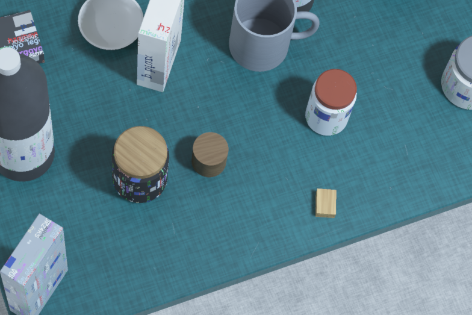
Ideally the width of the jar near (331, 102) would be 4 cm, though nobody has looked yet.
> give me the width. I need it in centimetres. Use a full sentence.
Edge to edge, the jar near (331, 102) spans 6 cm.
